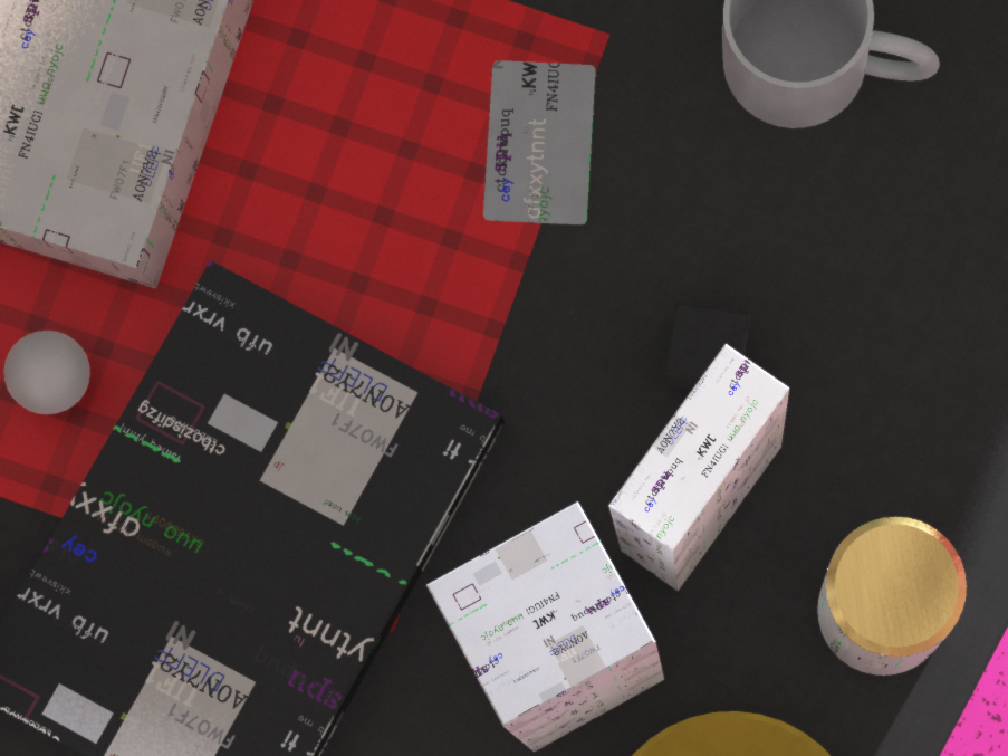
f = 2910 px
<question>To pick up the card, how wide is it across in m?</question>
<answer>0.05 m</answer>
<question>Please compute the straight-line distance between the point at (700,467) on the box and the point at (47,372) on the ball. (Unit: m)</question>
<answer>0.36 m</answer>
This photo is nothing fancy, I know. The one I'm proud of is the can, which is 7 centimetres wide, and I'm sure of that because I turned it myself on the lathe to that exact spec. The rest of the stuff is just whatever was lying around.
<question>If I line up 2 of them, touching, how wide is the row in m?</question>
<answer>0.14 m</answer>
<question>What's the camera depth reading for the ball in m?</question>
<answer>1.57 m</answer>
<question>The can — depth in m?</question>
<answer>1.46 m</answer>
